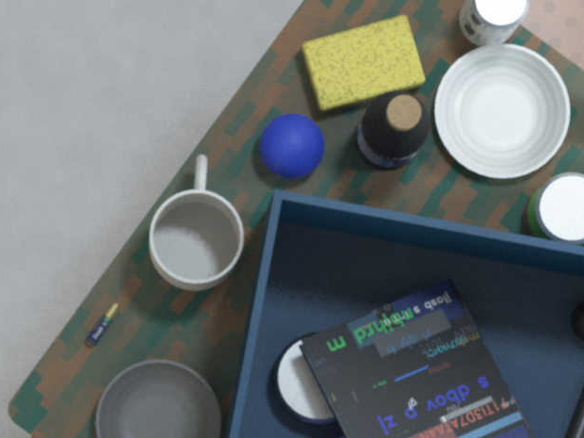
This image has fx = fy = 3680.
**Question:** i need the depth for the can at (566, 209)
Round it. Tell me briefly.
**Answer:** 334 cm or so.

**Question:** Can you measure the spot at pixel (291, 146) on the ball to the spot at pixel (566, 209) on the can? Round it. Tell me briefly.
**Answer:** Roughly 26 cm.

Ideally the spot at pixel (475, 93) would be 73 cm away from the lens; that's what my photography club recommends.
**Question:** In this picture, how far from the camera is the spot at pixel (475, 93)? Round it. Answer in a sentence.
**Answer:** The spot at pixel (475, 93) sits about 346 cm away.

